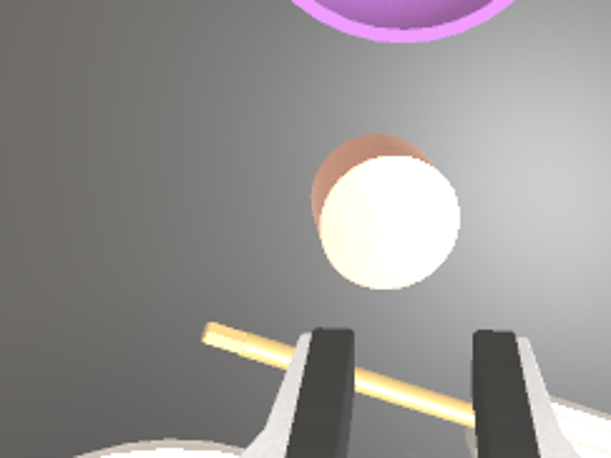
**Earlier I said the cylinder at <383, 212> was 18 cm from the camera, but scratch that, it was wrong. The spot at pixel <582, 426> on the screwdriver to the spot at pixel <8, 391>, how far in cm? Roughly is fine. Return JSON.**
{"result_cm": 15}

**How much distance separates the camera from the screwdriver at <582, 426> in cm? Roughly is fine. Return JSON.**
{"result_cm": 23}

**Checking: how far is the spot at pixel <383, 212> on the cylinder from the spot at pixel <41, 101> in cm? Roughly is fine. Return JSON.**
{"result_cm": 9}

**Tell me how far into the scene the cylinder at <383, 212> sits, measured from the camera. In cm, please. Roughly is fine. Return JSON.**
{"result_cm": 20}

